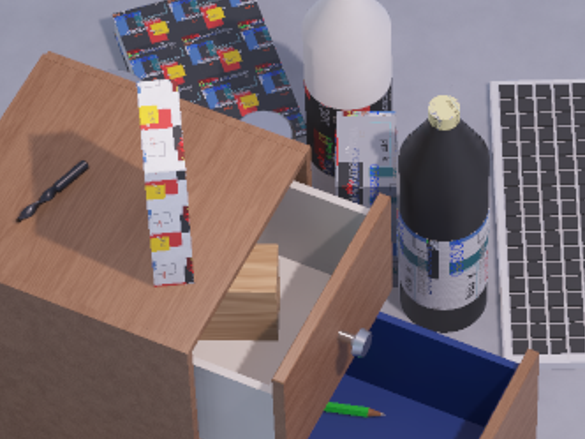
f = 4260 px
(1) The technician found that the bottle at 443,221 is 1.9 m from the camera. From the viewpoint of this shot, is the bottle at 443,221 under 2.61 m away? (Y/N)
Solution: Y
